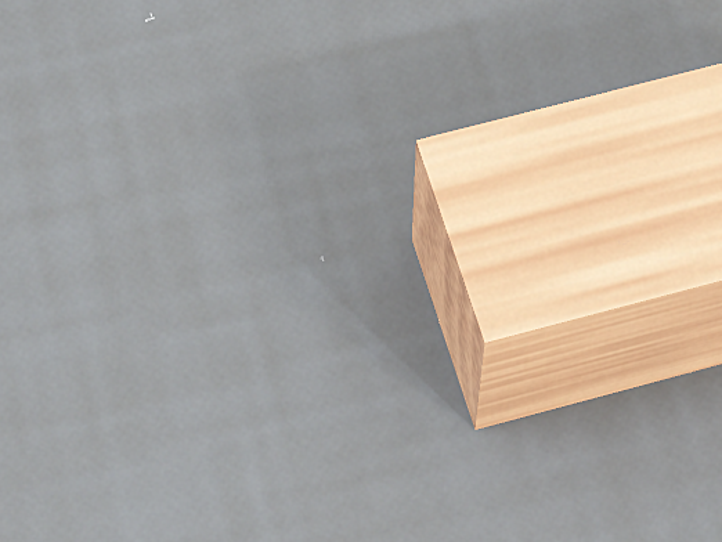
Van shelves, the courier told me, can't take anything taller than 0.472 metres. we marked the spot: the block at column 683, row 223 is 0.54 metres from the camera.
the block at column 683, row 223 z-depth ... 0.54 metres
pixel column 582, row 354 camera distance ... 0.549 metres
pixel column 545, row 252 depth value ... 0.537 metres
